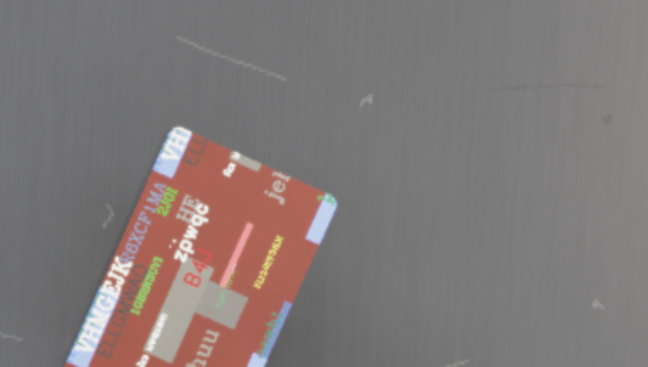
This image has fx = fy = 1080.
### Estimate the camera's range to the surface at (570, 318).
33.5 cm

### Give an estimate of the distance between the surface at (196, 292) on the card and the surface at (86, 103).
6.5 cm

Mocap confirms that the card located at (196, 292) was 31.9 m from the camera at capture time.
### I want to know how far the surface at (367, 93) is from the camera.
32.6 cm

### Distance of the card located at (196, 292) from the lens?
Roughly 31.9 cm. The 31.9 m figure must have the wrong number or unit.

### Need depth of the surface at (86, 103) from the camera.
31.4 cm

